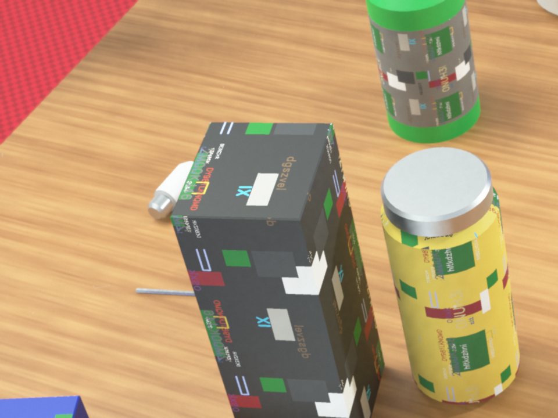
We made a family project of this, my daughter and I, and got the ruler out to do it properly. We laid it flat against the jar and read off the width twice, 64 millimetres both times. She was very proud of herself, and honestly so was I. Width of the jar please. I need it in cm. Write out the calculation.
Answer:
Actual size = 6.4 cm (as stated)
No estimate is needed, so the answer is 6.4 cm.
